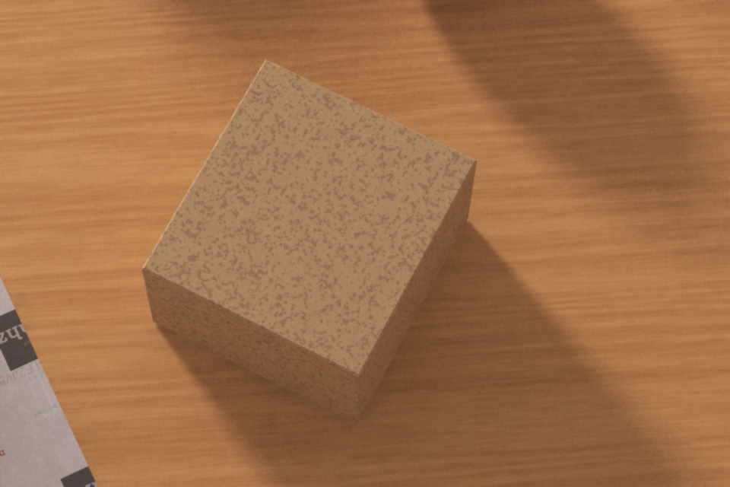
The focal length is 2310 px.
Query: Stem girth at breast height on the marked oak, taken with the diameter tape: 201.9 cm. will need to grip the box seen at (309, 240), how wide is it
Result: 11.6 cm
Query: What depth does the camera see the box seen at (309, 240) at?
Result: 95.1 cm
